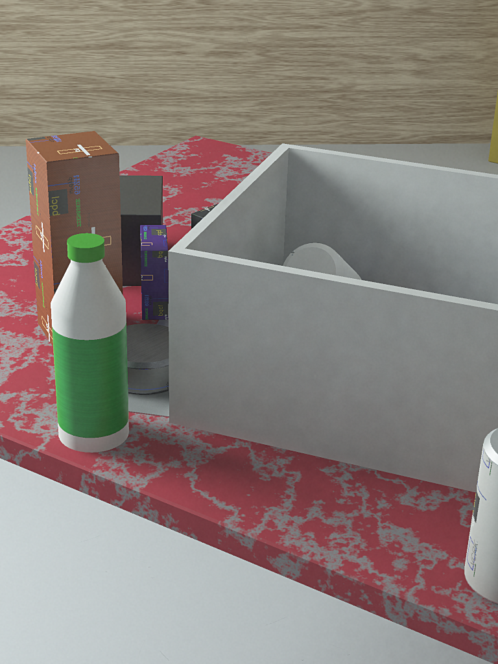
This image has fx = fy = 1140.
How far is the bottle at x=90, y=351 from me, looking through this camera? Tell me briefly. Looks like 93.7 cm.
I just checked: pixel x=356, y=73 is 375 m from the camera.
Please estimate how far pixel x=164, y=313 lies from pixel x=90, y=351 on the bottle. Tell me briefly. They're about 26.7 cm apart.
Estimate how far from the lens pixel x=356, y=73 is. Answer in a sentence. It looks closer to 375 cm, so I'd double-check that 375 m.
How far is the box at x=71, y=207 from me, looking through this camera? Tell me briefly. The depth is 106.8 cm.
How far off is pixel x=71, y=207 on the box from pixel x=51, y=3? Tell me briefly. Close to 267.6 cm.
